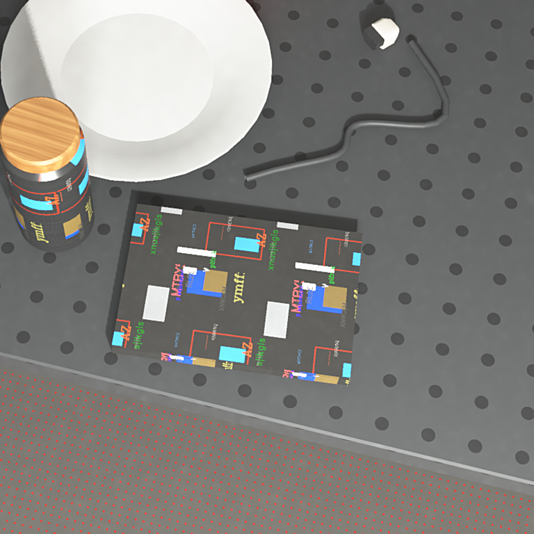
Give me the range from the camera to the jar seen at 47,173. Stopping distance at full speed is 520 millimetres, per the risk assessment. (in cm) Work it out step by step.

Real span: about 5.9 cm
Edges: (8, 184), (87, 164)
Span in the image = sqrt((87 - 8)^2 + (184 - 164)^2) = 81 px
Focal length: about 1150 px
Depth = focal length * real span / span in the image = 1150 * 5.9 / 81 = 83.8 cm
